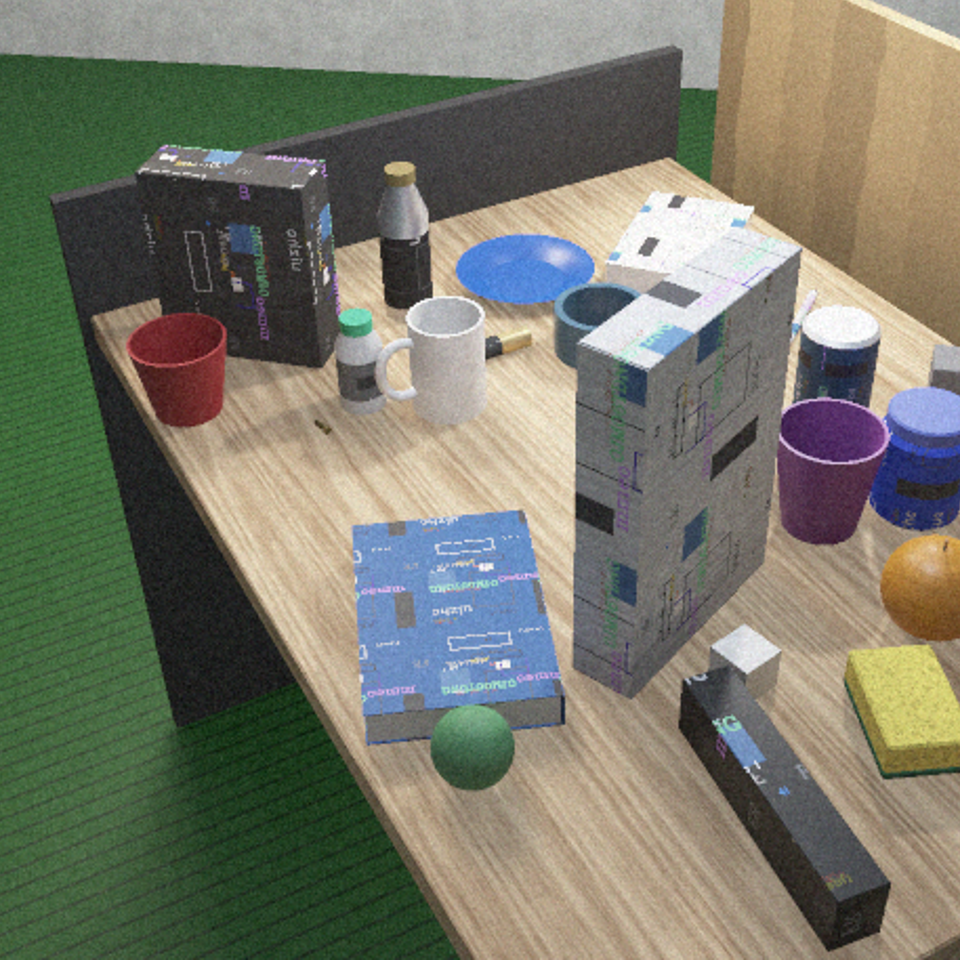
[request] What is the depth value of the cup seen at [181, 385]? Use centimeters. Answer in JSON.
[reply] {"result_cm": 127.2}
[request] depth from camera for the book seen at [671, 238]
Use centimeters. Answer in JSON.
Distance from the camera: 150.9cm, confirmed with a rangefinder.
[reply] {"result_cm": 150.9}
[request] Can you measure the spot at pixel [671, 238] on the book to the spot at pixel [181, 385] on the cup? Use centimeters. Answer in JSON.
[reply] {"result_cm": 55.8}
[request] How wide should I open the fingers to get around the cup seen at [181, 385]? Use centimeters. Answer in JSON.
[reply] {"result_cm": 7.7}
